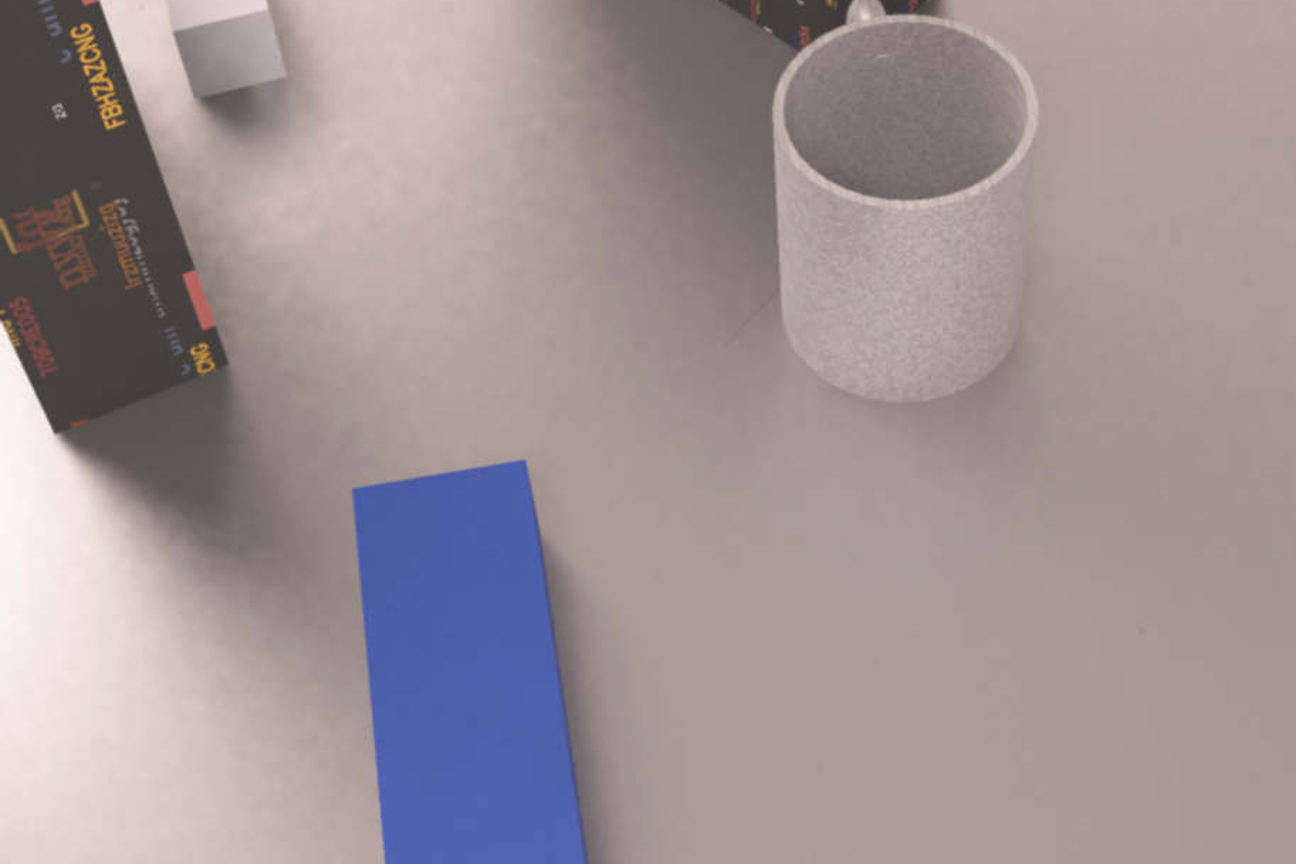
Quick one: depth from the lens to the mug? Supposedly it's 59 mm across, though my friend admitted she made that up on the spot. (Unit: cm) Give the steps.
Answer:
True size ~ 7.4 cm
Edge pixels: (777, 190), (1029, 211)
Apparent size = sqrt((1029 - 777)**2 + (211 - 190)**2) = 253 px
Focal length ~ 2340 px
Distance = focal length * true size / apparent size = 2340 * 7.4 / 253 = 68.4 cm
